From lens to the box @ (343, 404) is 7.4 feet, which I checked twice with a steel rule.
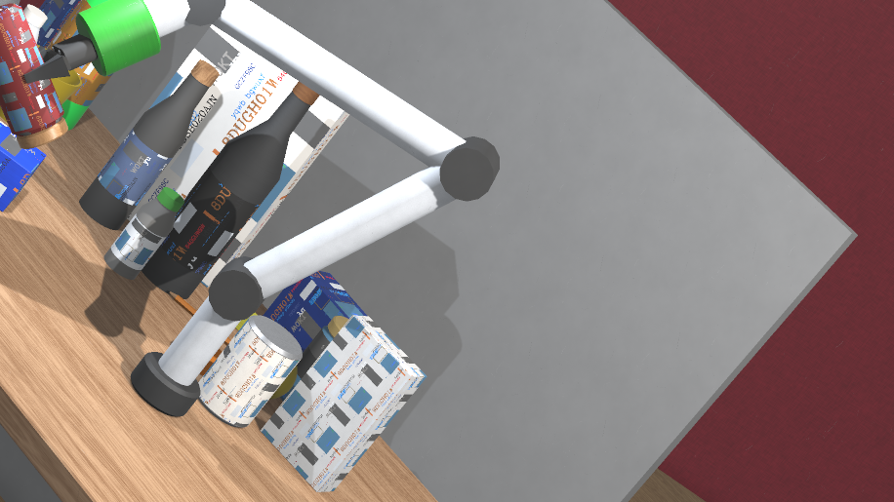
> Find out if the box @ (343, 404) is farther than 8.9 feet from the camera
no
